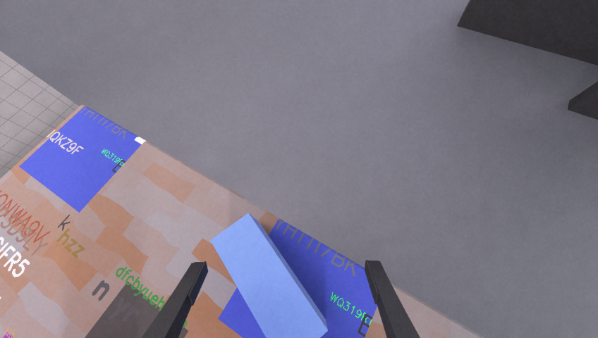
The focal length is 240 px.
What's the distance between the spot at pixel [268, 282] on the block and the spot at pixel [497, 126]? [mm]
approx. 1231 millimeters
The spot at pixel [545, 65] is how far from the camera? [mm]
approx. 1118 millimeters
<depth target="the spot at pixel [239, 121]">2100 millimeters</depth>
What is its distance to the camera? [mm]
2100 millimeters
